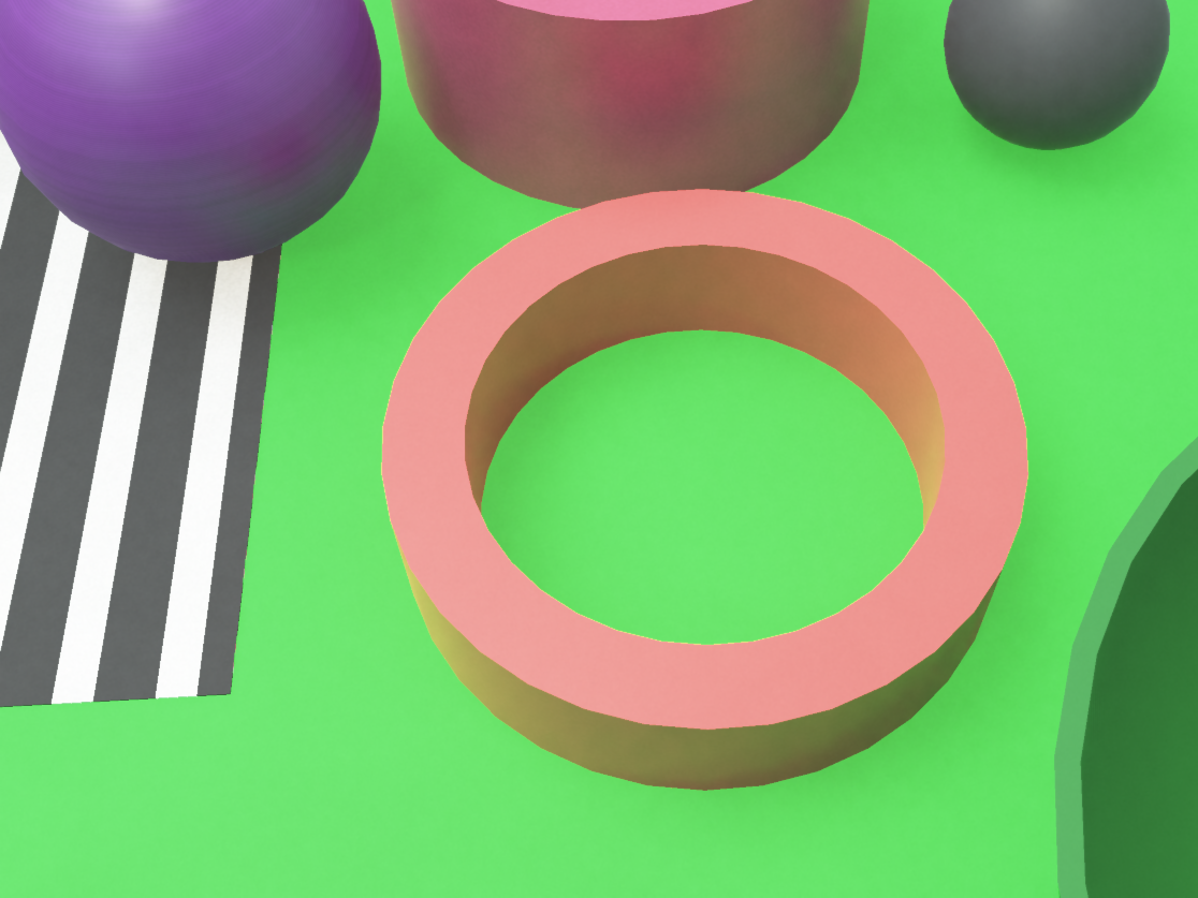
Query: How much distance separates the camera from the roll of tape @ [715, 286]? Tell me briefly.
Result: The depth is 0.266 m.
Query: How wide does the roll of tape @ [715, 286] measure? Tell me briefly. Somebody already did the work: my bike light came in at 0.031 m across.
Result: Looks like 0.1 m.
